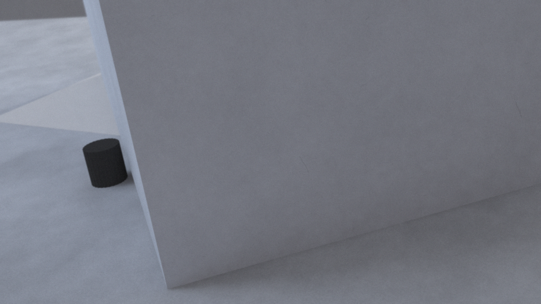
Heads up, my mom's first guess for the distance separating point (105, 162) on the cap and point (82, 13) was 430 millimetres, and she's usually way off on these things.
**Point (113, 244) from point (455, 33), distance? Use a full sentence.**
The 3D distance between point (113, 244) and point (455, 33) comes to 184 millimetres.

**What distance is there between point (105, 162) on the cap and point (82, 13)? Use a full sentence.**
Taking depth into account, point (105, 162) on the cap and point (82, 13) are 3002 millimetres apart.

